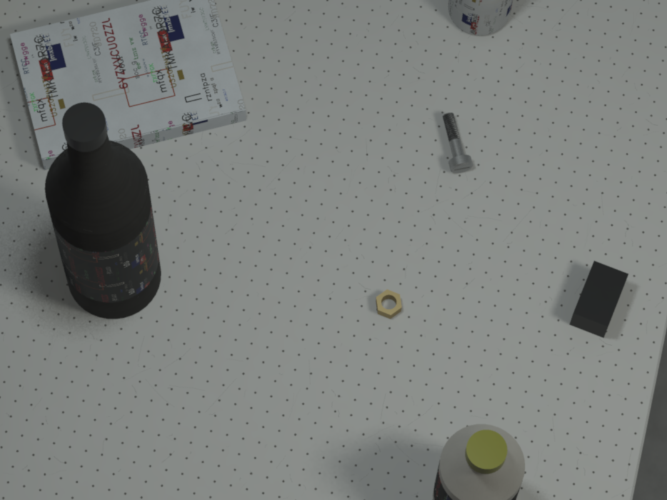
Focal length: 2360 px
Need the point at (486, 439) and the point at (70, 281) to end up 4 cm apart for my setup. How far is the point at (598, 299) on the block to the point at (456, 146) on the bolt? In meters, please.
~0.18 m
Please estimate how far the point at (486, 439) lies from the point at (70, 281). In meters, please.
Roughly 0.36 m in a straight line.
